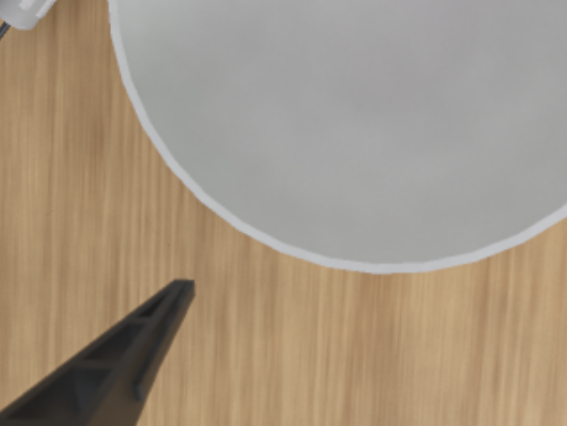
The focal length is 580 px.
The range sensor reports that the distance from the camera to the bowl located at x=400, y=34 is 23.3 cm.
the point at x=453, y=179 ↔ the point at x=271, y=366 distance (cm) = 11.7
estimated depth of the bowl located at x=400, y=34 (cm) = 23.3
